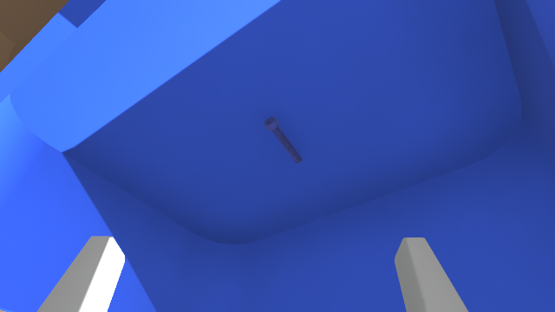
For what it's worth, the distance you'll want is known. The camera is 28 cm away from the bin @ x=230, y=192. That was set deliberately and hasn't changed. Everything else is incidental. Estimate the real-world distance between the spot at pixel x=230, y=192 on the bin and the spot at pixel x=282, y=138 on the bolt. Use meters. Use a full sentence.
In the real scene, the spot at pixel x=230, y=192 on the bin and the spot at pixel x=282, y=138 on the bolt are separated by 0.079 meters, point to point.
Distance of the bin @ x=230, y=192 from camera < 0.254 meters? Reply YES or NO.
NO
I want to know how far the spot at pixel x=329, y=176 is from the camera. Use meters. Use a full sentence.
Relative to the camera, the spot at pixel x=329, y=176 sits at a depth of 0.262 meters.
